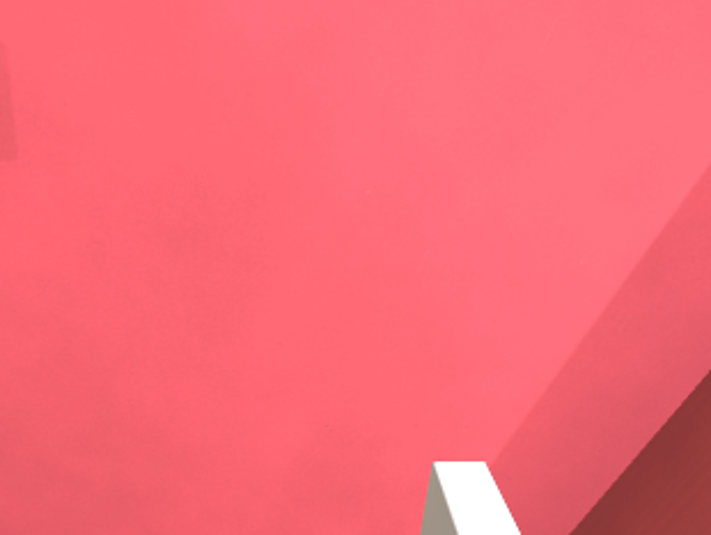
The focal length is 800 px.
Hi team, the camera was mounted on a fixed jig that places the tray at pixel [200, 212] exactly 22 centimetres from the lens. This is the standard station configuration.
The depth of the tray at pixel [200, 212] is 22 centimetres.
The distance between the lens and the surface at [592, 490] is 29.4 centimetres.
